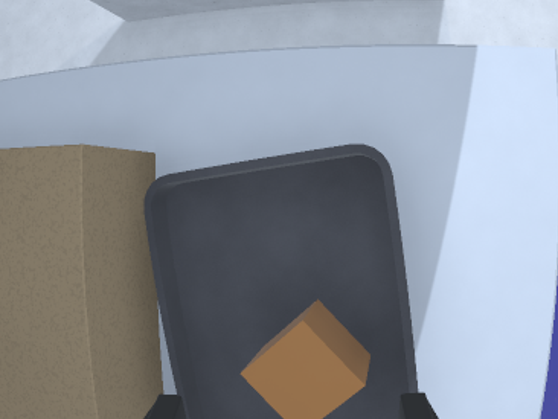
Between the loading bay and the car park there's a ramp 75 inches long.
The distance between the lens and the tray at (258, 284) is 12 inches.
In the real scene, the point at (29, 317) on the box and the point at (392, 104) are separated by 9 inches, point to point.
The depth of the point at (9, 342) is 10 inches.
